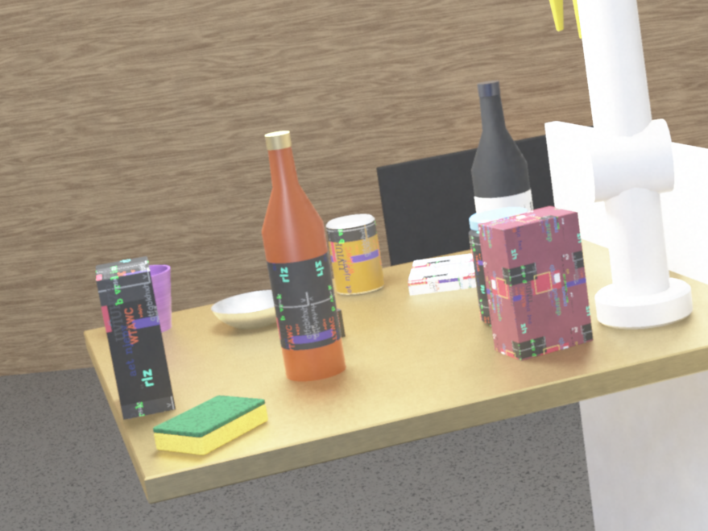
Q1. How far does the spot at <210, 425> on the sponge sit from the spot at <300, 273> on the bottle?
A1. 0.25 meters

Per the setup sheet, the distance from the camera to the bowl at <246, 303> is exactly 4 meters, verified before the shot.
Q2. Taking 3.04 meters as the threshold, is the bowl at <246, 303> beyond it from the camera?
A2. yes

